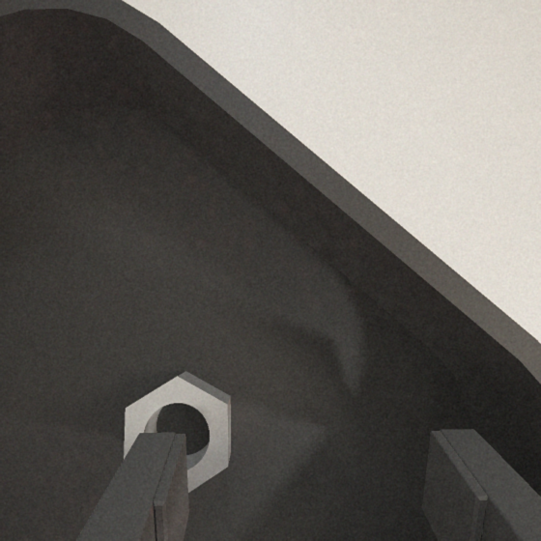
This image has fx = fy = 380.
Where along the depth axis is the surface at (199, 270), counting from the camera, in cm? about 11.6 centimeters
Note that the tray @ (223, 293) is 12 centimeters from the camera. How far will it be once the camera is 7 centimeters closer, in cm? 5 centimeters
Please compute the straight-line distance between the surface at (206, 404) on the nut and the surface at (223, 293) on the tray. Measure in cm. about 3.4 centimeters
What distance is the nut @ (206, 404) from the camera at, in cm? about 10.1 centimeters
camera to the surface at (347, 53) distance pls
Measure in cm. about 13.9 centimeters
